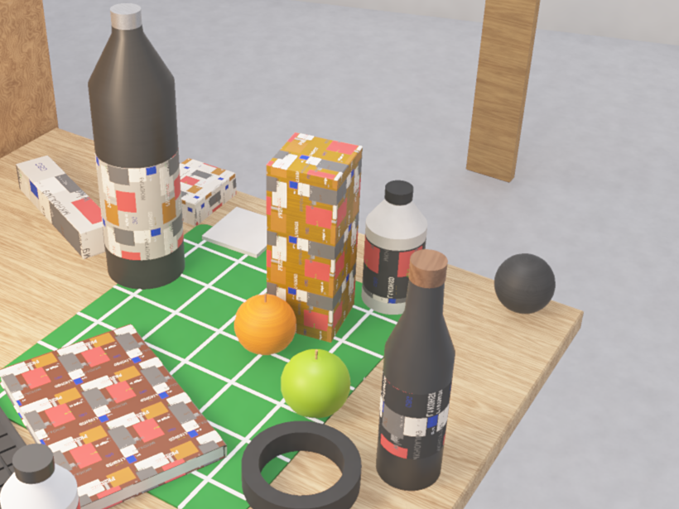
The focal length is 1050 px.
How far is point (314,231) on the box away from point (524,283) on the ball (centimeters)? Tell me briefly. ~24.4 cm
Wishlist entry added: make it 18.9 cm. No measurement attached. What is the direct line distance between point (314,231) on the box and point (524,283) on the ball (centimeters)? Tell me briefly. The distance is about 24.4 cm.
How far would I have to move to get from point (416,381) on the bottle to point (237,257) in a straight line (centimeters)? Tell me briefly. Around 41.6 cm.
